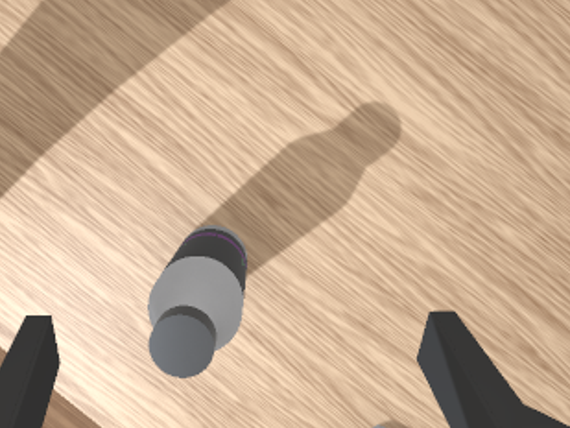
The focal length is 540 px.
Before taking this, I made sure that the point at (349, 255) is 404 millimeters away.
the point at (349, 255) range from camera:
404 millimeters
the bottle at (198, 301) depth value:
257 millimeters
